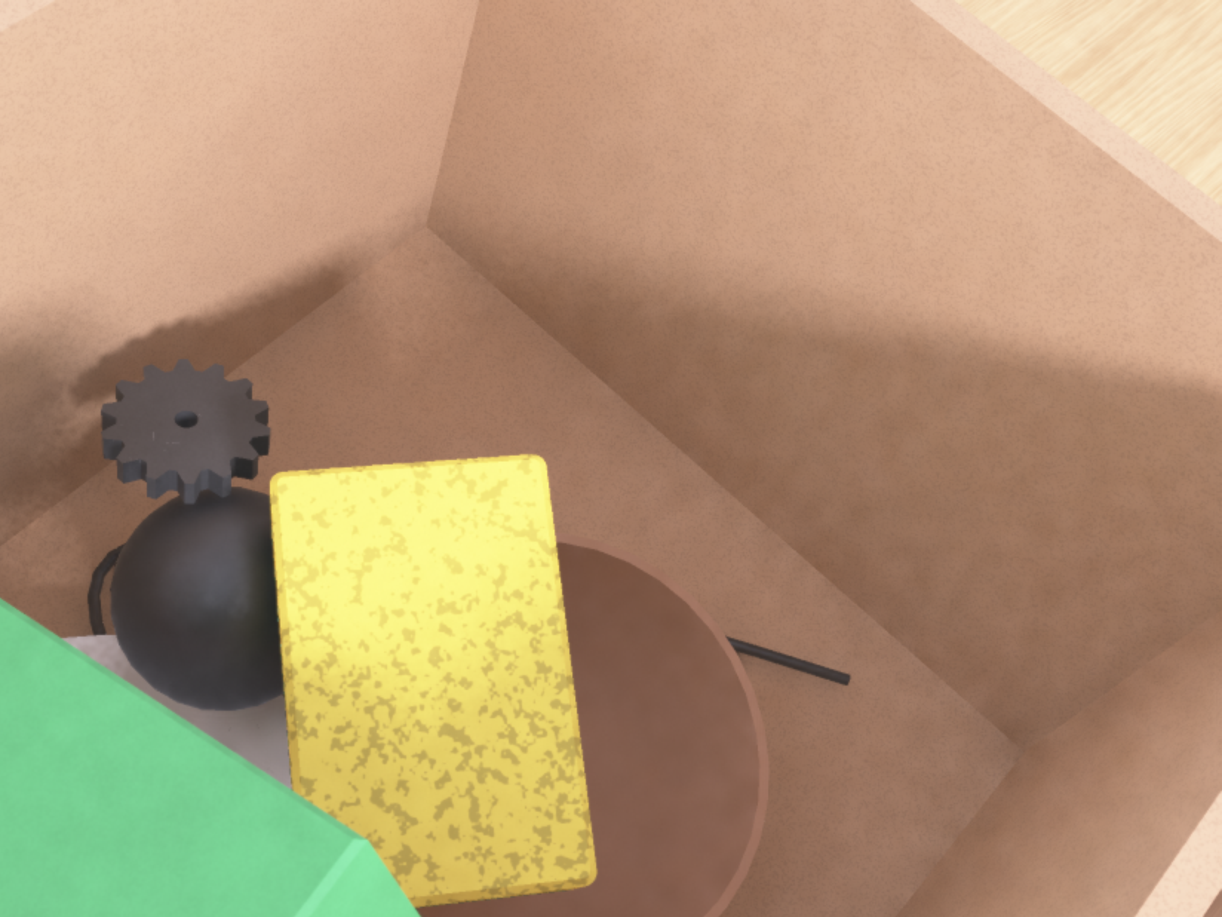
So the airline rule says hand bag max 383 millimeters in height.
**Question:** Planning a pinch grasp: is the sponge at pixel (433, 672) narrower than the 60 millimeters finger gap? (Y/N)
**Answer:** N.

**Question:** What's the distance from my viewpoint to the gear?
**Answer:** About 460 millimeters.

